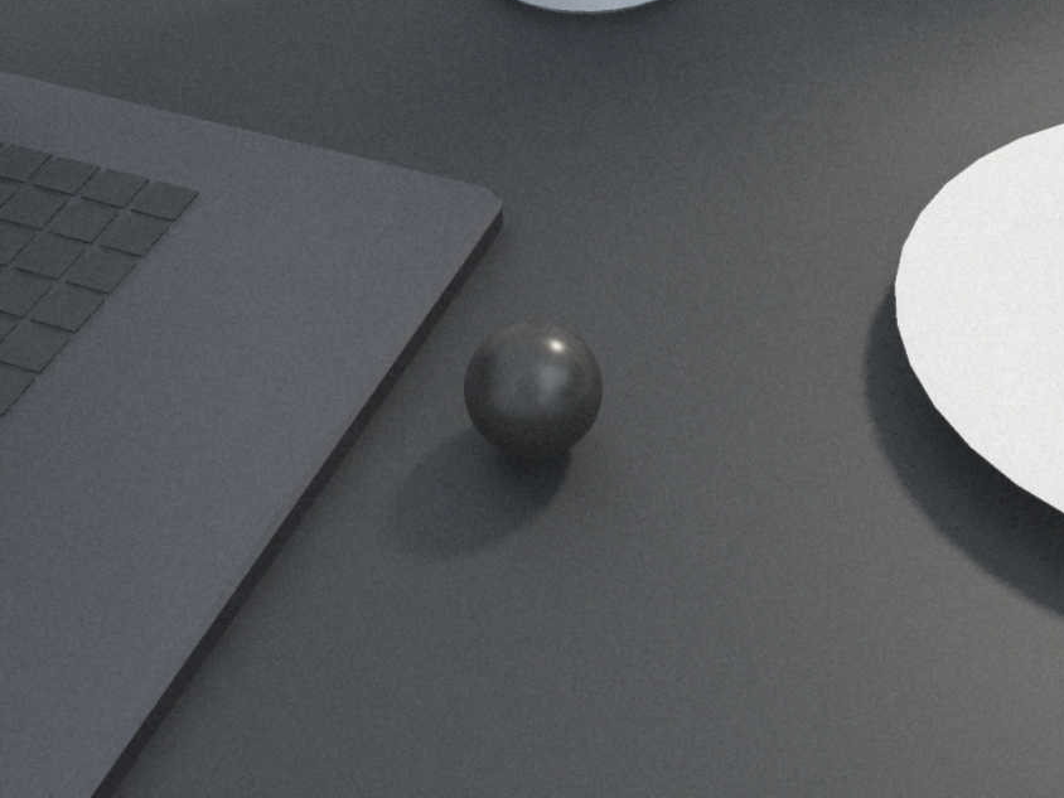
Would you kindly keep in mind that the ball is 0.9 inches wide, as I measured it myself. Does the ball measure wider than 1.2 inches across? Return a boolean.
False
